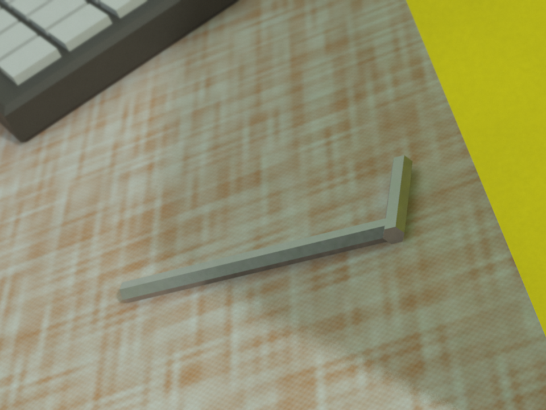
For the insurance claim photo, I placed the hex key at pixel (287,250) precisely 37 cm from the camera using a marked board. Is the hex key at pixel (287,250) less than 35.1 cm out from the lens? no
